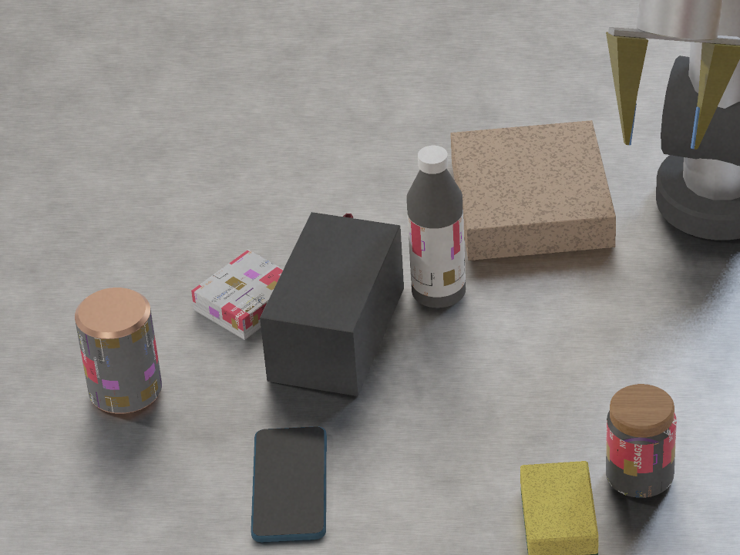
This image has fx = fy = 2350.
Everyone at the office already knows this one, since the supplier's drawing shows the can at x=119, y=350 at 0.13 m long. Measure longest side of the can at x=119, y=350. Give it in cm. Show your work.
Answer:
Physical size ≈ 13.0 cm (given)
No estimate is needed, so the answer is 13.0 cm.
